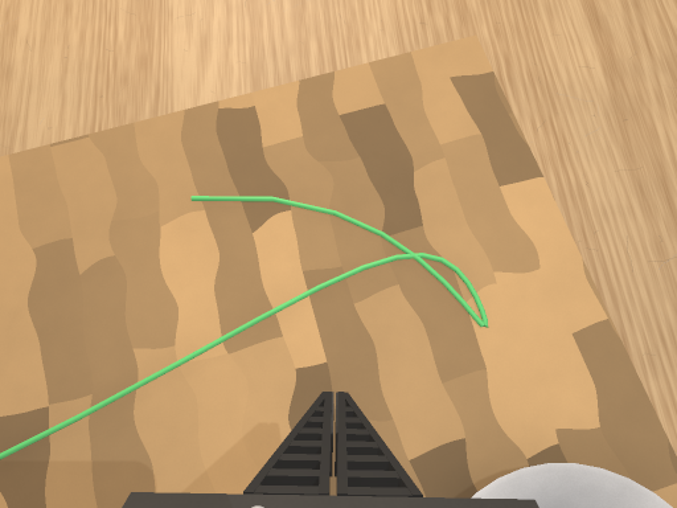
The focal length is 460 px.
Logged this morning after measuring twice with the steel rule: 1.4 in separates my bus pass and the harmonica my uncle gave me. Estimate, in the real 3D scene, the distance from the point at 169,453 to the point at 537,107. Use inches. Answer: 12.2
